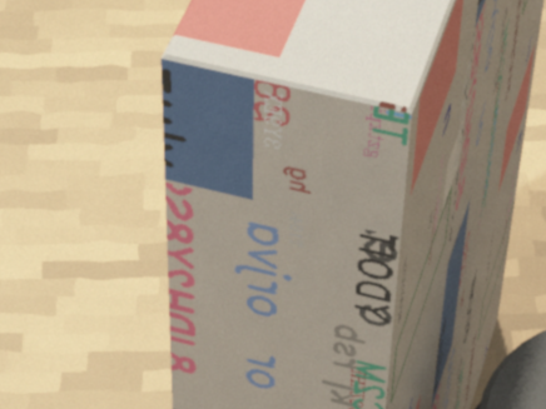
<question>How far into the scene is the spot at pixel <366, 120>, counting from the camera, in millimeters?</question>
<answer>Approximately 418 mm.</answer>
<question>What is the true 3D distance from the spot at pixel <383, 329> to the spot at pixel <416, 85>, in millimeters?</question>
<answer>Approximately 70 mm.</answer>
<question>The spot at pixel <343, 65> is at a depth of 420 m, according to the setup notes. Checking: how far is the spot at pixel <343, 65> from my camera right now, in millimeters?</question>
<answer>It looks closer to 421 mm, so I'd double-check that 420 m.</answer>
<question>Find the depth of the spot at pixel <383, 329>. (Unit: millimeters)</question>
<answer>Approximately 464 mm.</answer>
